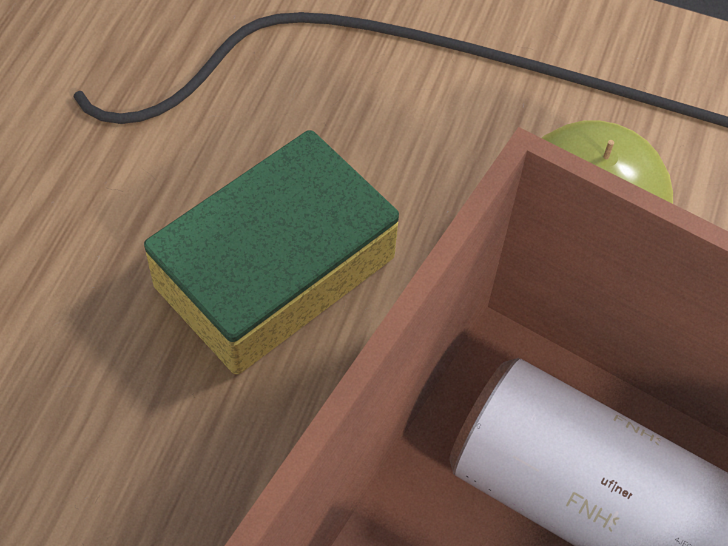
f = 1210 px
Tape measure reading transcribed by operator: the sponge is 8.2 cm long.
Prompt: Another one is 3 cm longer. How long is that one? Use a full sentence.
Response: That would be 11.2 cm.

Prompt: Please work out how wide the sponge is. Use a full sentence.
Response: The width of the sponge is 5.7 cm.

